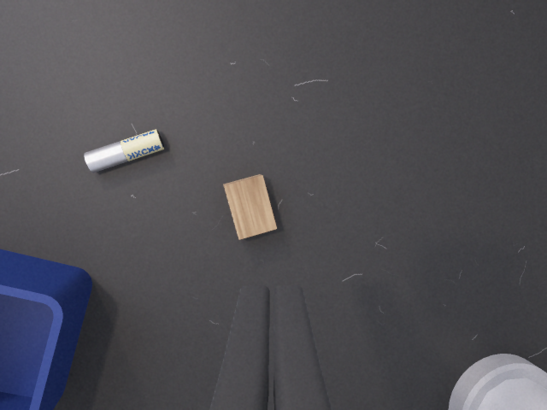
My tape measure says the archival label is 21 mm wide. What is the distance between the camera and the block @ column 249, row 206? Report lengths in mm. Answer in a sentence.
I'd say 292 mm.
